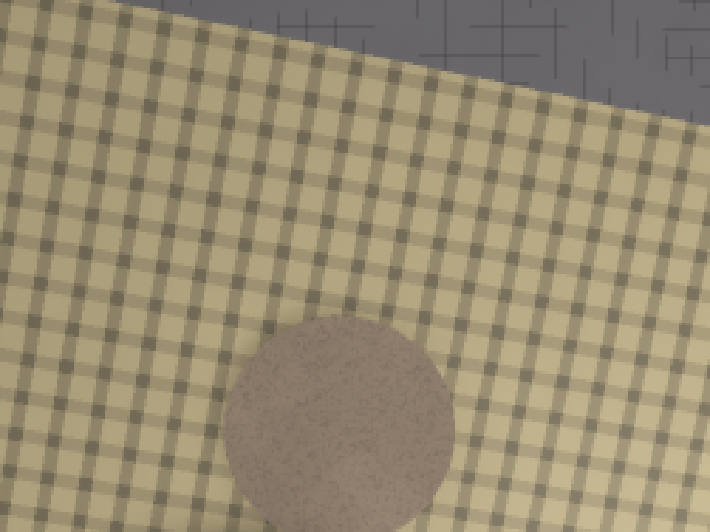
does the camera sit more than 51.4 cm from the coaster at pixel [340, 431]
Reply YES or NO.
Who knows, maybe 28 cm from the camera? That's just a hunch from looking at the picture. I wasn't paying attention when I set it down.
NO
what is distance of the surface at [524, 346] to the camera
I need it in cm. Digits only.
38.6
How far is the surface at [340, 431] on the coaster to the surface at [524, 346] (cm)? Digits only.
8.7
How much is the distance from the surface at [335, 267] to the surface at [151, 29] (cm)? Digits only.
12.2
